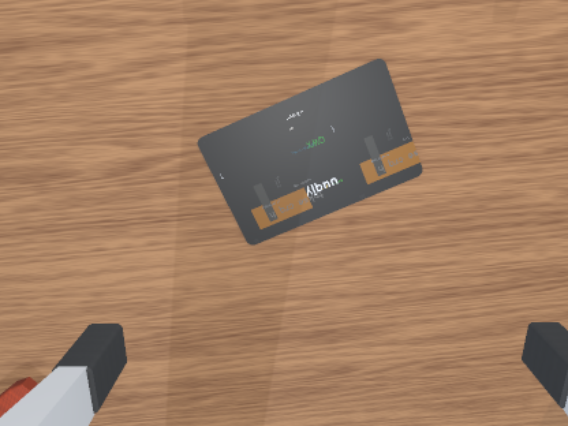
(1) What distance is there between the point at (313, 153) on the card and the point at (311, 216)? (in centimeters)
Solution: 2.9
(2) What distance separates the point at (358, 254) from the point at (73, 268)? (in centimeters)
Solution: 13.3
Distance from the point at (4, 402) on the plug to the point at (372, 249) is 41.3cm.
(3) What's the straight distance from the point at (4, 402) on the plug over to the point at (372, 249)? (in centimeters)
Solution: 41.3
